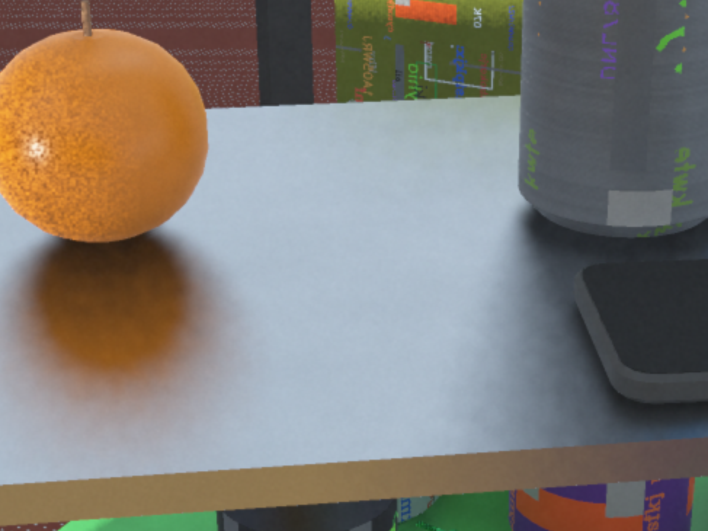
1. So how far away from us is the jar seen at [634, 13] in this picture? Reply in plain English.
It's roughly 46.5 centimetres from the lens.
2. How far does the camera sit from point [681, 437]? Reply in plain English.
38.6 centimetres.
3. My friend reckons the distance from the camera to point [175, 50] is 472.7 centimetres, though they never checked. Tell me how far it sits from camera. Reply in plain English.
477.4 centimetres.
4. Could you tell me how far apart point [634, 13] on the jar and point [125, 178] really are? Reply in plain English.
15.2 centimetres
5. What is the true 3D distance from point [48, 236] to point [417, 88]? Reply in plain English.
Somewhere around 38.4 centimetres.
